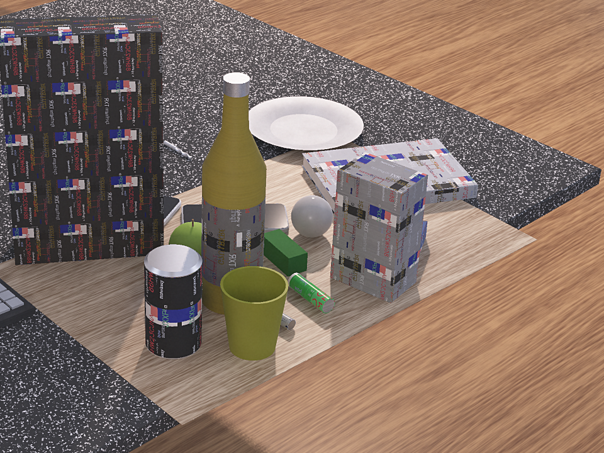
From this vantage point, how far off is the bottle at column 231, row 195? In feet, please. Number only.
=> 5
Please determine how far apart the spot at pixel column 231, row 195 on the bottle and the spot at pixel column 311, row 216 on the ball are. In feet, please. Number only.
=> 0.8
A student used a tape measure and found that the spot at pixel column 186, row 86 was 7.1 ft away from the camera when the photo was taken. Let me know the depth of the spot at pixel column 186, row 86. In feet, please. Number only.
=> 7.1
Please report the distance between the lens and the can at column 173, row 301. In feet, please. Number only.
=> 4.9
